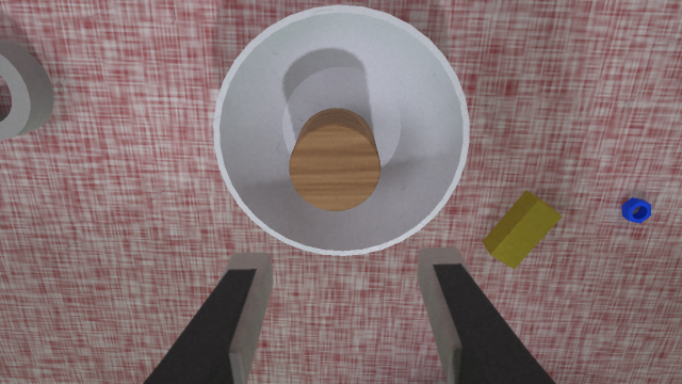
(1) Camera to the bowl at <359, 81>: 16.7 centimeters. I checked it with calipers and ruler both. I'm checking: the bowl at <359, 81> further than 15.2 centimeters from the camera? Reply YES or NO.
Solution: YES
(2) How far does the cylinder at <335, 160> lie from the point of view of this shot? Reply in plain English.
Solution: That's 14.7 centimeters.
